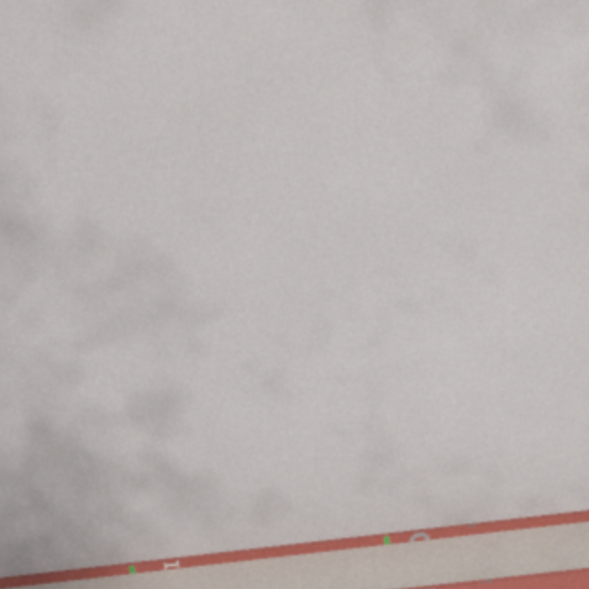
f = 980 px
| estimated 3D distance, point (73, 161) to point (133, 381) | 3 centimetres. |
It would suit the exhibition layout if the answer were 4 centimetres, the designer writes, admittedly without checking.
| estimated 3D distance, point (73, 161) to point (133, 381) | 3 centimetres. |
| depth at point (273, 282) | 14 centimetres. |
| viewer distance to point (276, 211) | 14 centimetres. |
